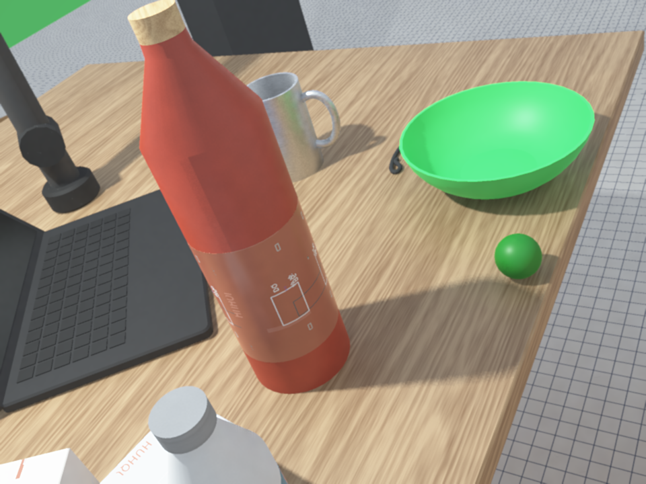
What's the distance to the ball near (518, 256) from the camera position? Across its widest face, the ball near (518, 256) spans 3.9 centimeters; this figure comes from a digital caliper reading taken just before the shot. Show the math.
Physical size ≈ 3.9 cm (as stated)
Endpoints: (501, 240), (534, 272)
Size in pixels = √((534 − 501)² + (272 − 240)²) = 46 px
Focal length ≈ 650 px
Depth = focal length × physical size / size in pixels = 650 × 3.9 / 46 = 55.1 cm
